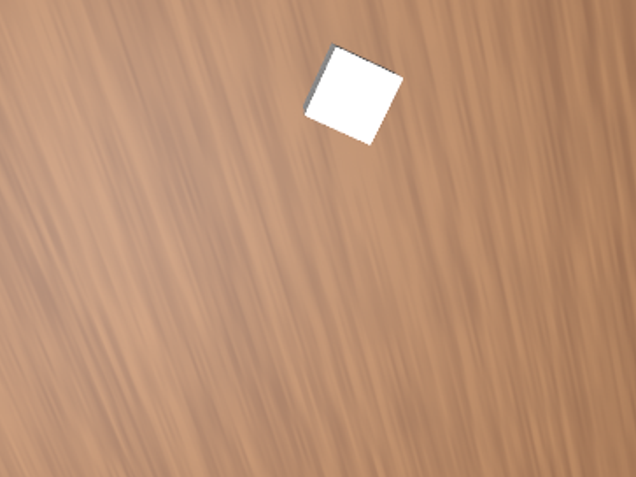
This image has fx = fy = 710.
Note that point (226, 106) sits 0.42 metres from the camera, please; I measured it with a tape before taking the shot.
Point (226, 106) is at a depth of 0.42 metres.
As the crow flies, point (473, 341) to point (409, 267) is 0.07 metres.
